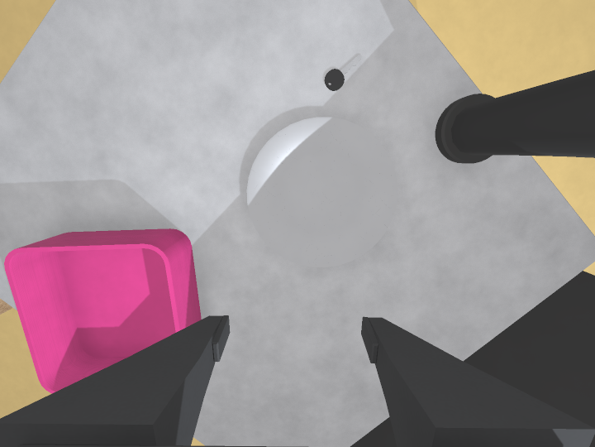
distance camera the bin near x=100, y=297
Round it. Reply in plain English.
The depth is 45 cm.
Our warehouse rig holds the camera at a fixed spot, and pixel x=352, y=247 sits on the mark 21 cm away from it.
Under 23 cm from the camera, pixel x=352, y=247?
yes
